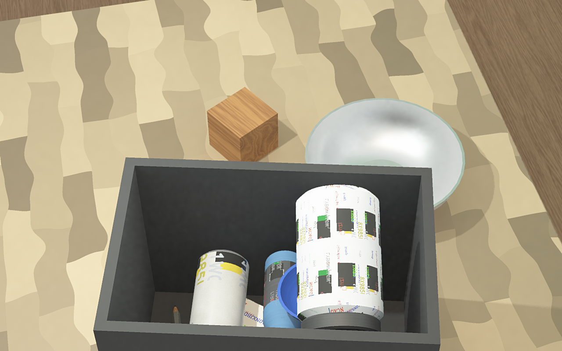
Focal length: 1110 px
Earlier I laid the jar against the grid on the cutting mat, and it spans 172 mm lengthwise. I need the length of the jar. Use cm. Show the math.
Actual span = 17.2 cm (from the question)
So the length is 17.2 cm.
